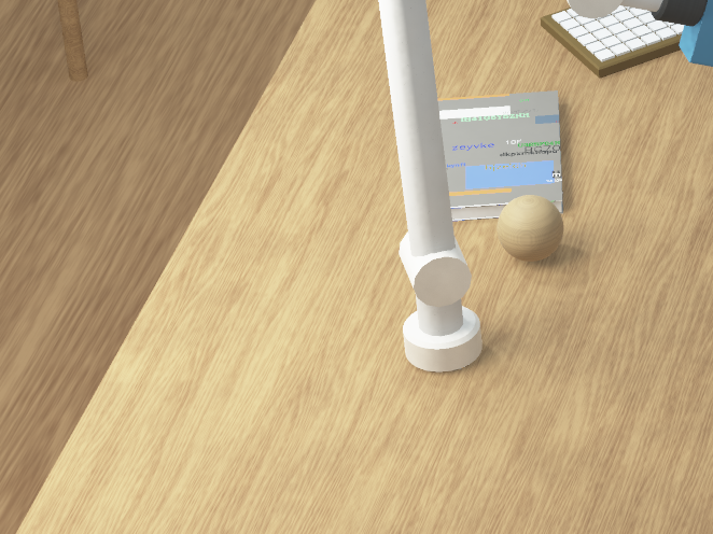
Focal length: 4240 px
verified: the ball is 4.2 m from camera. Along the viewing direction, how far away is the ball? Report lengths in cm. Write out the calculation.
Depth = 420.0 cm (from the question)
So the depth is 420.0 cm.
